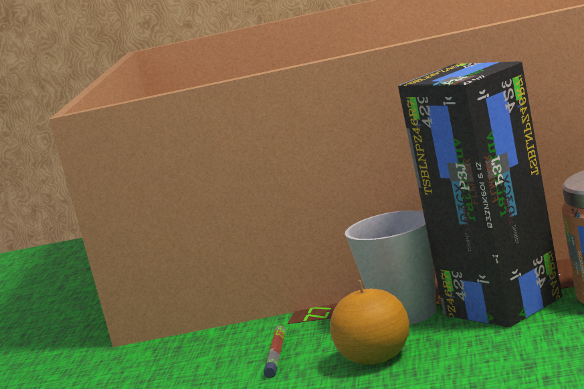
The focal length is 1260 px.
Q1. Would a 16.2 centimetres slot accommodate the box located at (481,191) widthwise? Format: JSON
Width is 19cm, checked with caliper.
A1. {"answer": false}

